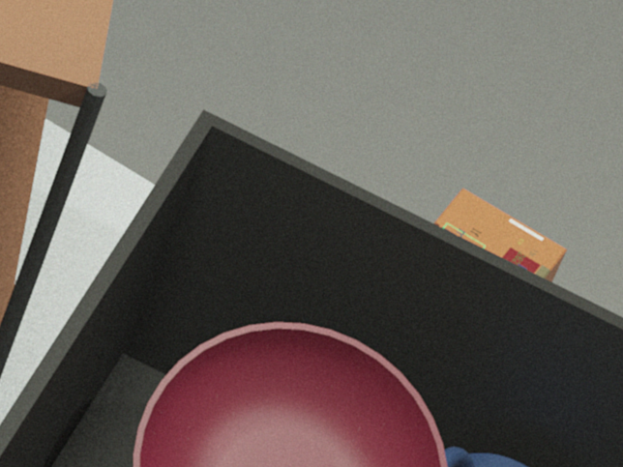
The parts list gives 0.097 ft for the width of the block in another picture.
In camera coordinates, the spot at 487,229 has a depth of 9 ft.
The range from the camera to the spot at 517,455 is 9 ft.
